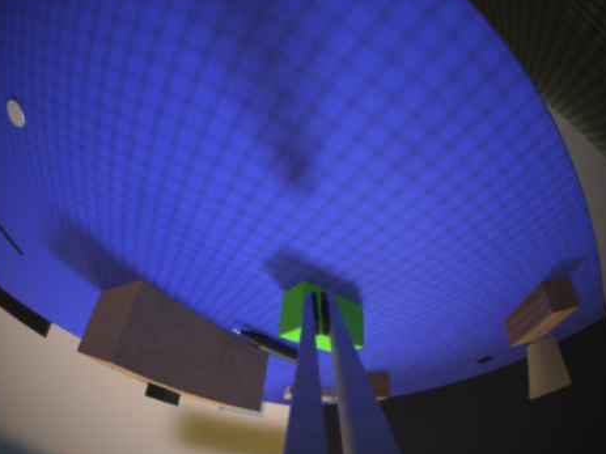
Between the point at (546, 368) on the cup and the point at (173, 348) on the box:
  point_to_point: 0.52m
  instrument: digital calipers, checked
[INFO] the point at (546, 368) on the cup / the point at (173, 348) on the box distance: 0.52m
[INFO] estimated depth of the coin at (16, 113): 0.089m
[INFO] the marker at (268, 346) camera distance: 0.272m
